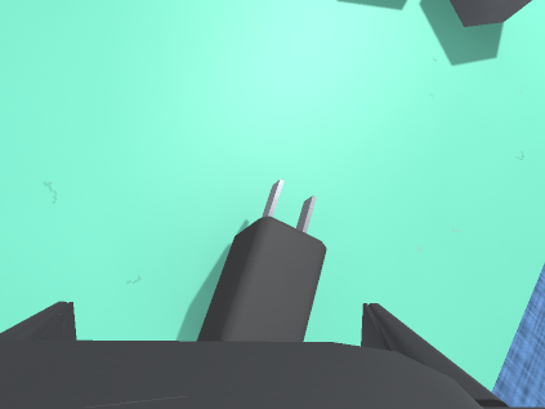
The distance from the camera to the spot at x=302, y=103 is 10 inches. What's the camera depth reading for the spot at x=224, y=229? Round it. 8 inches
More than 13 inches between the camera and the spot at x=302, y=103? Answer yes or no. no
